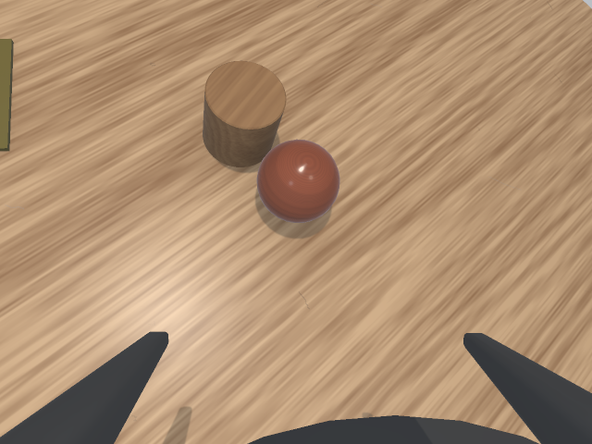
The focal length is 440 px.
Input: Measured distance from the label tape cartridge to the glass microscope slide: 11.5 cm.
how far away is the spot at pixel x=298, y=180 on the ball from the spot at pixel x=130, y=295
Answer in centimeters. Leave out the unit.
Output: 12.8
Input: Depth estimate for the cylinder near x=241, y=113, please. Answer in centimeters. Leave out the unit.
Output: 28.1
